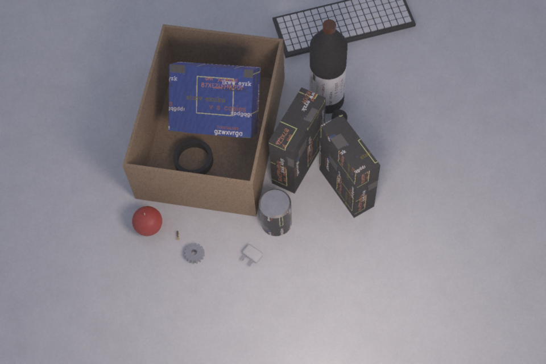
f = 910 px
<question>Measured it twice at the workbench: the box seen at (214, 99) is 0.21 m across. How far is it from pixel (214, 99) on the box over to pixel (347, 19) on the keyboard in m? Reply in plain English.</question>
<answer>The straight-line distance between pixel (214, 99) on the box and pixel (347, 19) on the keyboard is 0.49 m.</answer>
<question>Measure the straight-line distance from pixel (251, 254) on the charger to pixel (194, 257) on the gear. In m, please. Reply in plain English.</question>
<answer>The 3D distance between pixel (251, 254) on the charger and pixel (194, 257) on the gear comes to 0.13 m.</answer>
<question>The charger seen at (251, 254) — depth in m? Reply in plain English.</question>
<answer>The distance between the lens and the charger seen at (251, 254) is 2.09 m.</answer>
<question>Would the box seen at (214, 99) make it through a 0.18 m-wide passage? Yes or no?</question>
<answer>no</answer>
